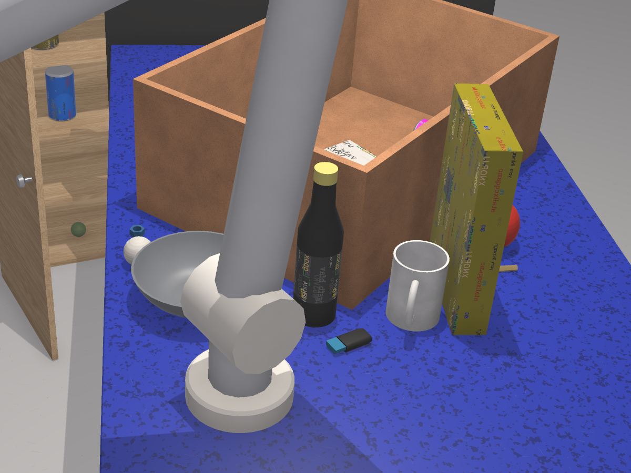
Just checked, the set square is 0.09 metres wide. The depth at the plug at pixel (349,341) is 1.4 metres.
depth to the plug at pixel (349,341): 1.4 metres
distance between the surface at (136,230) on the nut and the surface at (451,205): 0.49 metres
